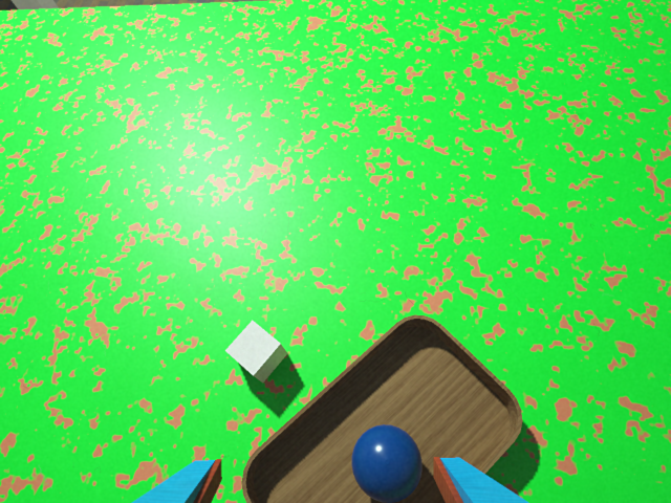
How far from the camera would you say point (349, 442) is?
About 26.7 cm
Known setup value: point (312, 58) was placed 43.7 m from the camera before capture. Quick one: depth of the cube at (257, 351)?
About 27.6 cm
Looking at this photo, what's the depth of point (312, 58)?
That 43.7 m doesn't fit this picture. I'd estimate 43.7 cm.
